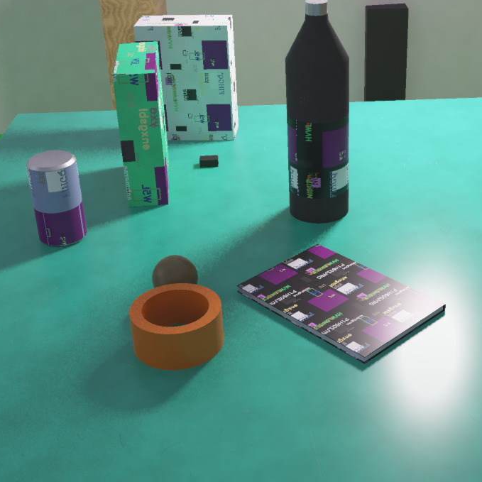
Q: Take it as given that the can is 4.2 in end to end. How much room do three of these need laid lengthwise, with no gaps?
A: 12.6 in
